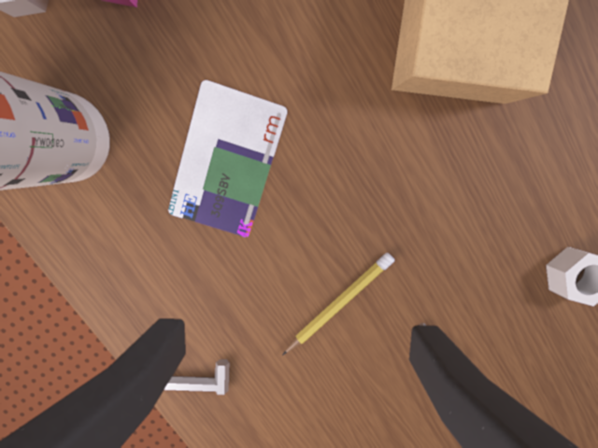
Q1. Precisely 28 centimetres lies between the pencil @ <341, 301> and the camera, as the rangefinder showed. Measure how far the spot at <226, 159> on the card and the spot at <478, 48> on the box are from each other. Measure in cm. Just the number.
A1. 18.3

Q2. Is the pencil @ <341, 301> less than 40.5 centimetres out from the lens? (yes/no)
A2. yes

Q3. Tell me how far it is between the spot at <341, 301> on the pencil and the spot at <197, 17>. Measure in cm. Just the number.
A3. 23.7

